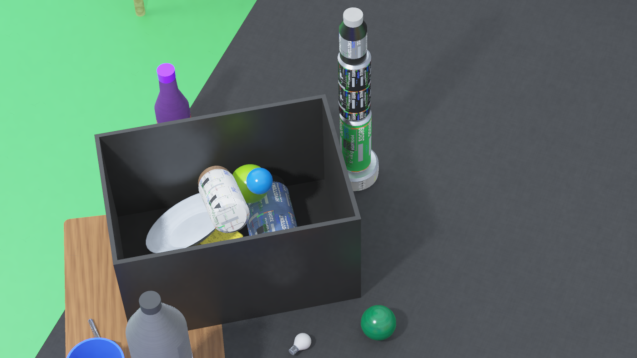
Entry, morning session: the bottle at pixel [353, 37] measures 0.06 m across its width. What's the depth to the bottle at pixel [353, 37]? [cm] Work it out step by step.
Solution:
Real size ≈ 6.0 cm (your figure)
Endpoints: (339, 36), (366, 36)
Apparent size = 366 − 339 = 27 px
Focal length ≈ 1390 px
Depth = focal length × real size ÷ apparent size = 1390 × 6.0 ÷ 27 = 308.9 cm
